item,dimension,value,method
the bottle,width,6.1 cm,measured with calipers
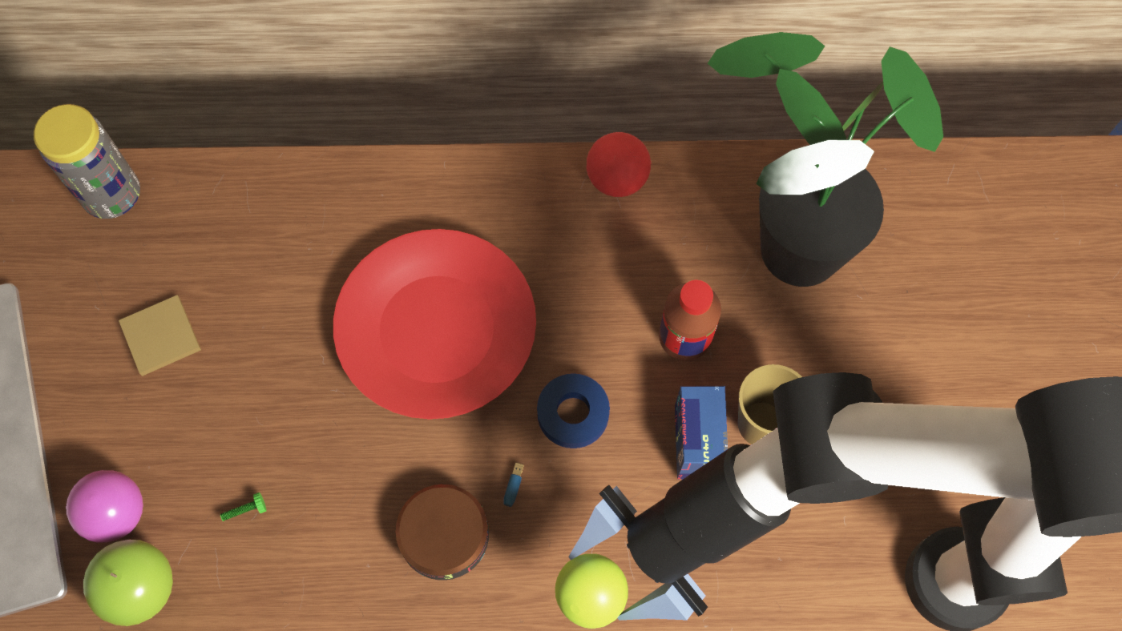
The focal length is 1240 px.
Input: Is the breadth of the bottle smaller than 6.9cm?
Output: Yes.
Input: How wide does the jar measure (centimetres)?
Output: 7.3cm.
